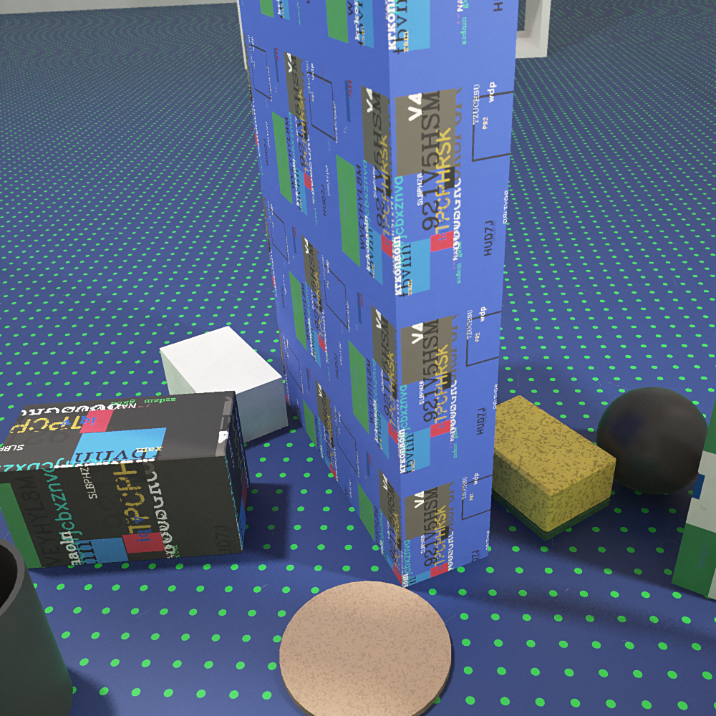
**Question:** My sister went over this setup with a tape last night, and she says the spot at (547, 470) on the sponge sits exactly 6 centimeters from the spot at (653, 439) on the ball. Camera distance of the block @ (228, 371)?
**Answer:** The camera is 51.4 centimeters from the block @ (228, 371).

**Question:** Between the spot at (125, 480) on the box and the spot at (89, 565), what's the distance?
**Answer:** It comes to 6.7 centimeters.

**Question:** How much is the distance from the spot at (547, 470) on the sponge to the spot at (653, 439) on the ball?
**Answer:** Straight line: 6 centimeters.

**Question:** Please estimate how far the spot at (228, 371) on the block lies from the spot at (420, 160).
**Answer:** I get 27 centimeters.

